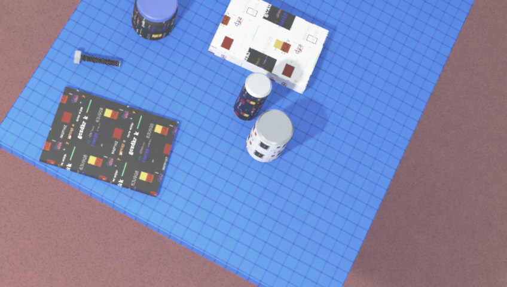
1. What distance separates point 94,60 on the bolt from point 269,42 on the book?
~0.36 meters
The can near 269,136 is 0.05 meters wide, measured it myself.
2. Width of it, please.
0.05 meters
